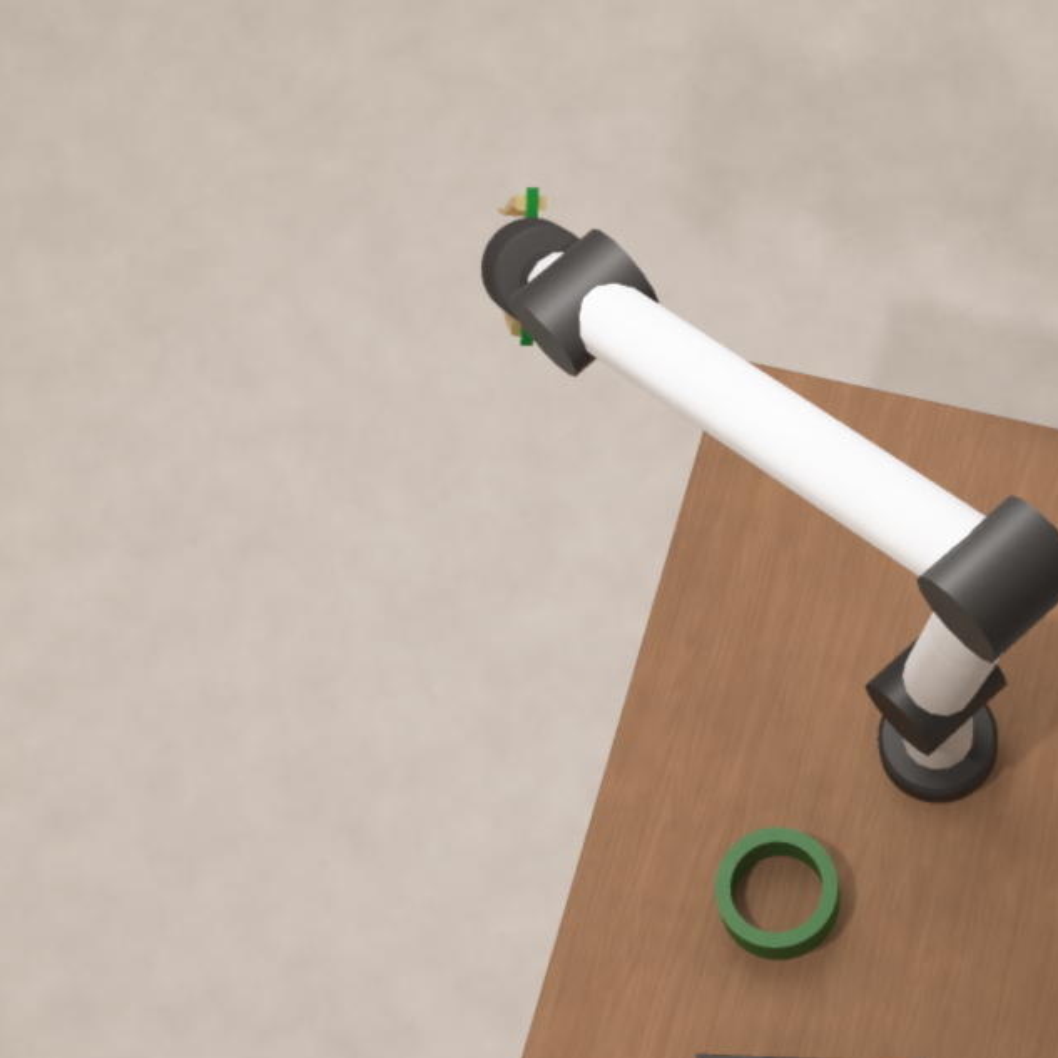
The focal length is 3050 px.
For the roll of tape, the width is 0.1 metres.
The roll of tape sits 2.52 metres from the camera.
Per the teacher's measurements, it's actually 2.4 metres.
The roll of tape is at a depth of 2.4 metres.
